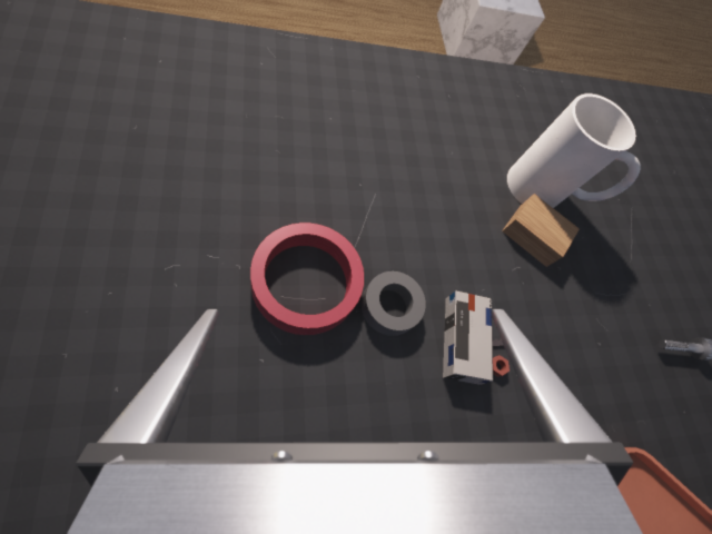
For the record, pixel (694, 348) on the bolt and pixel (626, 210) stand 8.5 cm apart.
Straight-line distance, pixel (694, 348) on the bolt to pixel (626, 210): 8.5 cm.
